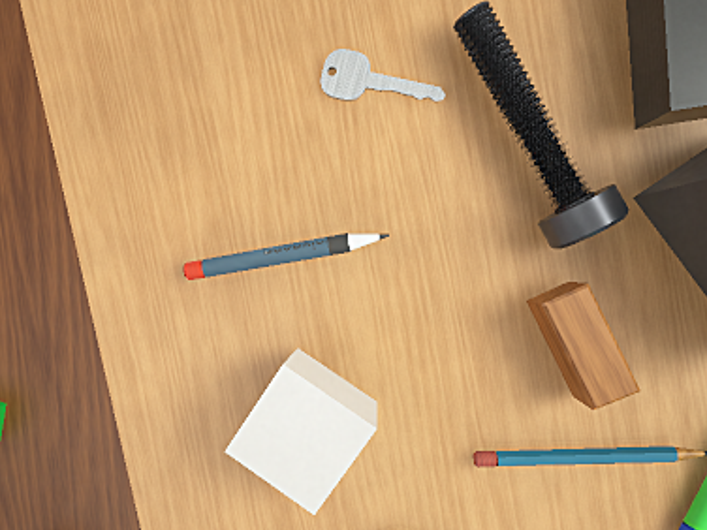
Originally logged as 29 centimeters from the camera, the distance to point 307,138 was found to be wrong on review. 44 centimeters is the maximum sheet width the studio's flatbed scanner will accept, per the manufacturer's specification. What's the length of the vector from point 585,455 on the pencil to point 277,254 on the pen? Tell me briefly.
approx 16 centimeters
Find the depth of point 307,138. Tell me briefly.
Point 307,138 sits about 27 centimeters away.
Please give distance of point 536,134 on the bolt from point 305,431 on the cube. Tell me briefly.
About 15 centimeters.
